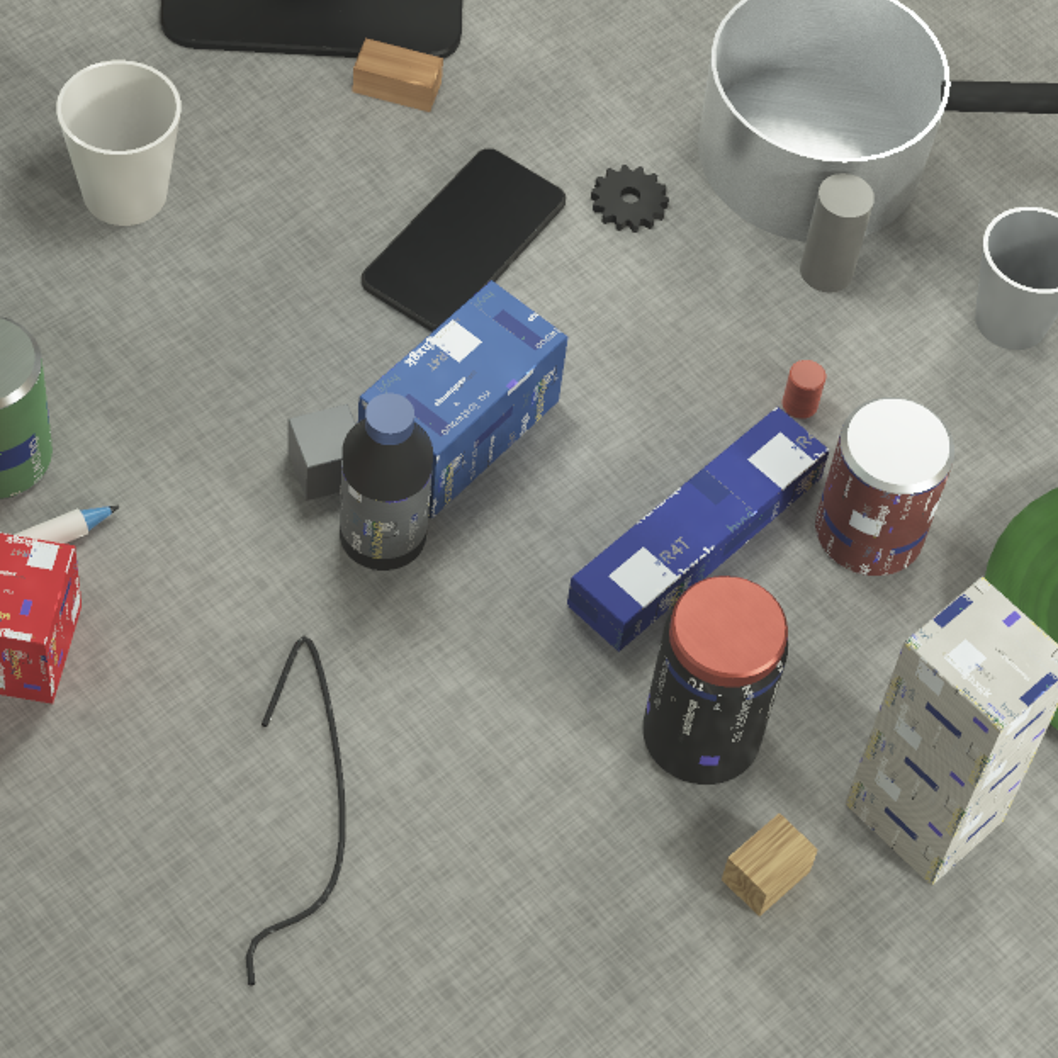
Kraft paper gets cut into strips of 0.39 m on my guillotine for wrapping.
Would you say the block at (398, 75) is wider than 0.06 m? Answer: no
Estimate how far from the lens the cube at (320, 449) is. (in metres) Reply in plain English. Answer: It's about 1.85 m away.
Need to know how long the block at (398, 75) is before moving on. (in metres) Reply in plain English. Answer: Probably 0.06 m.
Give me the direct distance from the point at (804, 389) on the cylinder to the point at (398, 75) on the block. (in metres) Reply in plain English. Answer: approx 0.38 m
